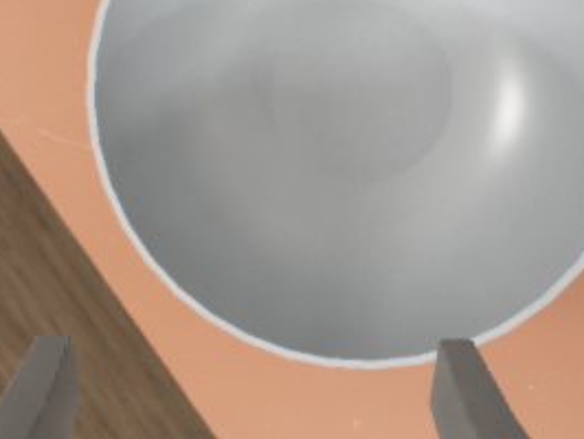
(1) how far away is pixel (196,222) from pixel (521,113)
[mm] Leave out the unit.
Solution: 135
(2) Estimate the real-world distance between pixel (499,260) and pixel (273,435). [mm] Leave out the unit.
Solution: 150
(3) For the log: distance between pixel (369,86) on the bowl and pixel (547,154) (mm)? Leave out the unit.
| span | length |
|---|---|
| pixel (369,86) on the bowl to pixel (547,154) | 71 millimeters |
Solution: 71
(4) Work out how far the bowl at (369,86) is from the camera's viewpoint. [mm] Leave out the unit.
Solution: 279
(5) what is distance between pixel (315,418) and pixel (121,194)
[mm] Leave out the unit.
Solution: 146
